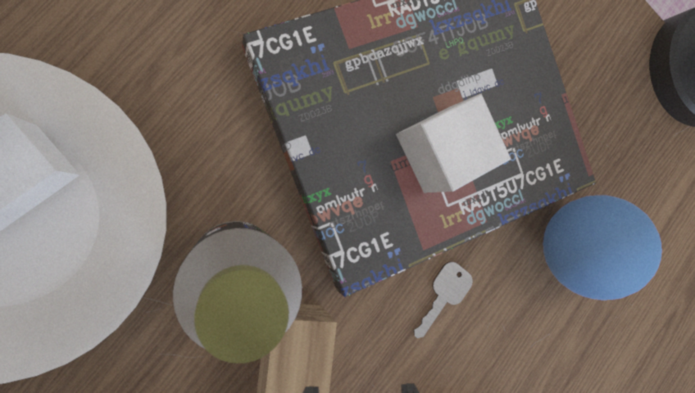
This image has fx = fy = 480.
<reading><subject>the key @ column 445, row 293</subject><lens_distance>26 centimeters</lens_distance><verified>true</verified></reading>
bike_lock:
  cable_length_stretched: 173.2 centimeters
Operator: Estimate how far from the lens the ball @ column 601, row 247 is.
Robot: 23 centimeters.
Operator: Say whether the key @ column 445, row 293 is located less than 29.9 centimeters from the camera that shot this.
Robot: Yes.
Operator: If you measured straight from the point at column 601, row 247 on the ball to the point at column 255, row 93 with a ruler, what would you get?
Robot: 18.6 centimeters.
